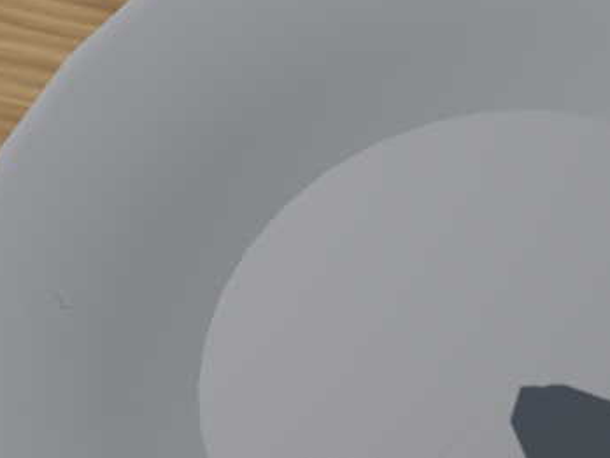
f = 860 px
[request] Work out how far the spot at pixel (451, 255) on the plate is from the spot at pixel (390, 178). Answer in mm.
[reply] about 22 mm
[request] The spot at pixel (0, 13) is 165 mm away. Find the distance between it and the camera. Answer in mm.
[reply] 165 mm
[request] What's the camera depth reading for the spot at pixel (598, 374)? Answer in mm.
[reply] about 195 mm
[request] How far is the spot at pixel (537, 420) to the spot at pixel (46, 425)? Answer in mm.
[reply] about 109 mm
